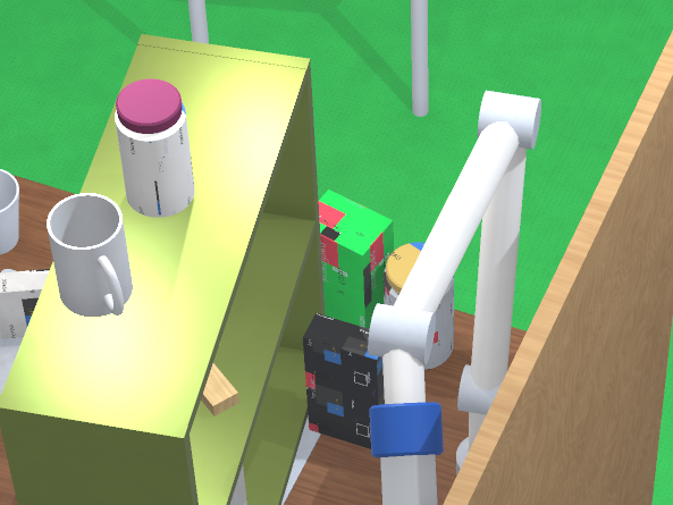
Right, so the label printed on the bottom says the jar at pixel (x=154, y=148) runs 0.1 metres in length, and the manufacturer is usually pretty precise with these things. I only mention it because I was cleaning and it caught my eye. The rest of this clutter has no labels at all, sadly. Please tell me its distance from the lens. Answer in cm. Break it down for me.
Physical span = 10.0 cm, as given
Edges: (145, 79), (164, 216)
Span in the image = √((164 - 145)² + (216 - 79)²) = 138 px
Focal length ≈ 2580 px
Distance from the camera = focal length · physical span / span in the image = 2580 · 10.0 / 138 = 187.0 cm
